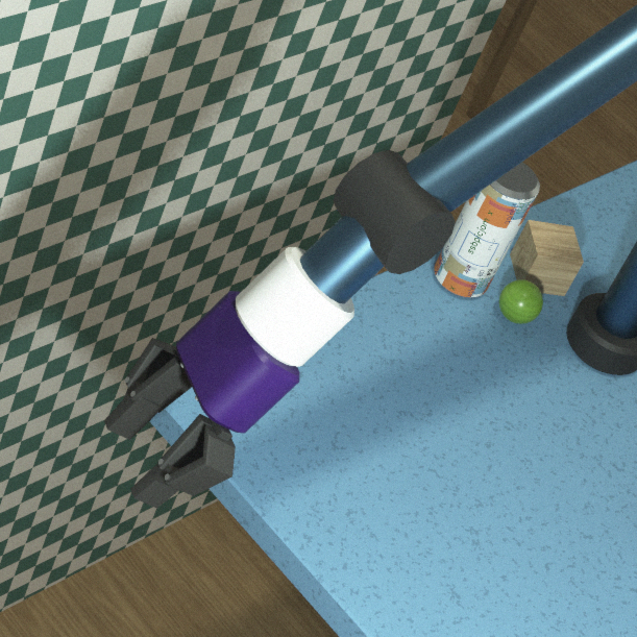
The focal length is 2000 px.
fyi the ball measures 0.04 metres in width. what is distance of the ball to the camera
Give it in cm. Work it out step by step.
Actual span ~ 4.0 cm (given)
Opposite edges: (499, 301), (542, 301)
Apparent span = 542 - 499 = 43 px
Distance = focal length * actual span / apparent span = 2000 * 4.0 / 43 = 186.0 cm
